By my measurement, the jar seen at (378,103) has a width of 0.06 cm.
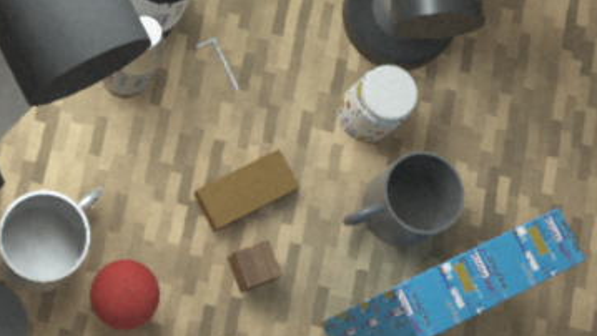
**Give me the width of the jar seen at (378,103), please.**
That 0.06 cm doesn't fit this picture. I'd estimate 0.06 metres.

